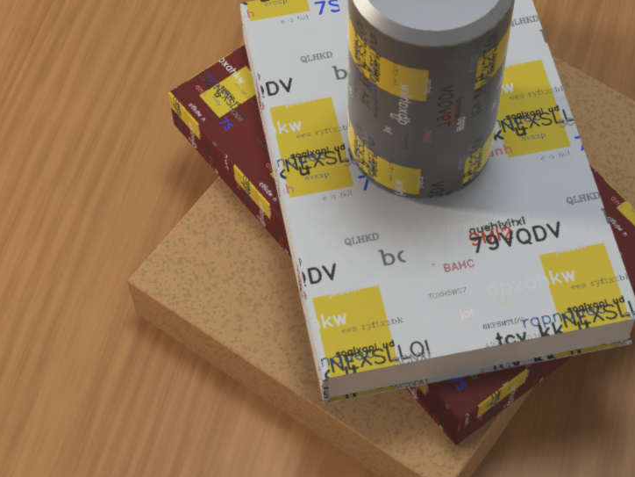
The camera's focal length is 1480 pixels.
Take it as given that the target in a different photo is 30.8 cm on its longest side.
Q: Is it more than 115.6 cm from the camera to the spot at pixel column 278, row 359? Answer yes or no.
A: No
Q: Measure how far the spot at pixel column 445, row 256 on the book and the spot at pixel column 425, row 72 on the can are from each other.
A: 10.5 cm
